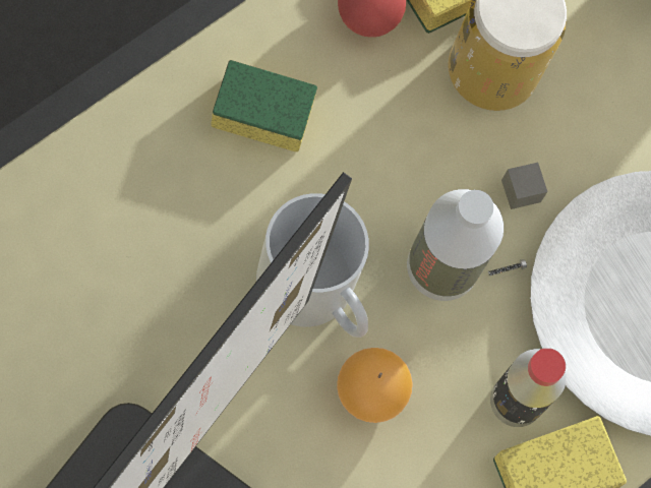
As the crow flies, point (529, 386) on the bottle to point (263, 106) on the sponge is 0.36 m.
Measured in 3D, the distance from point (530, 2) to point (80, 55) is 1.04 m.
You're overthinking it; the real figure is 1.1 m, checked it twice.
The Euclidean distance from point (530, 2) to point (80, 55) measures 1.1 m.
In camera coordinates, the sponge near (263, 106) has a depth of 1.82 m.
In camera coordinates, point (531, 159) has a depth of 1.88 m.
